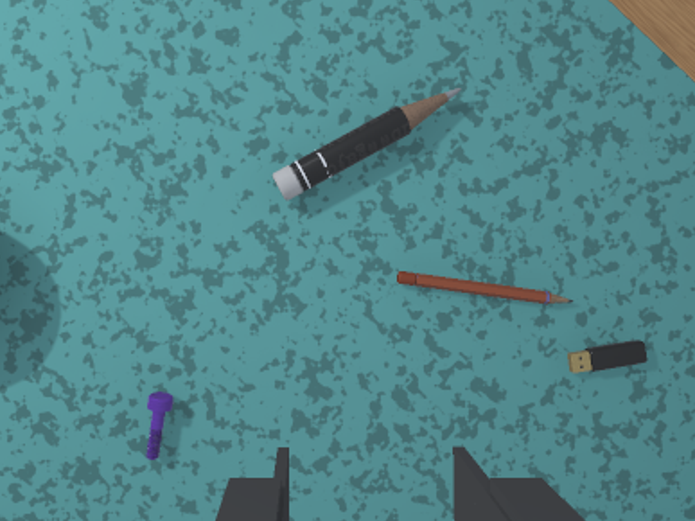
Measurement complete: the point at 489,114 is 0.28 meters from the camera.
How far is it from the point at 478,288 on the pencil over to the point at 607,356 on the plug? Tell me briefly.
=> Straight line: 0.081 meters.
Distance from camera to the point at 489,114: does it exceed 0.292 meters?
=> No
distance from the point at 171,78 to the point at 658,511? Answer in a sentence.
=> I get 0.369 meters.
